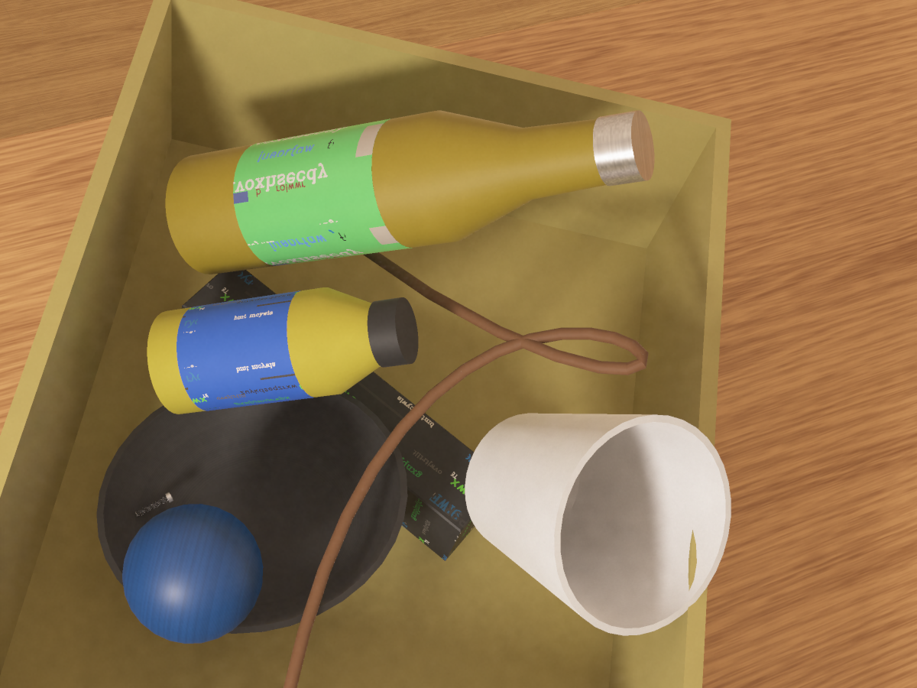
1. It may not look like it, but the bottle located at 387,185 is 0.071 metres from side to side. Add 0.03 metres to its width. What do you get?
0.101 metres.
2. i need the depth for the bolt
0.753 metres.
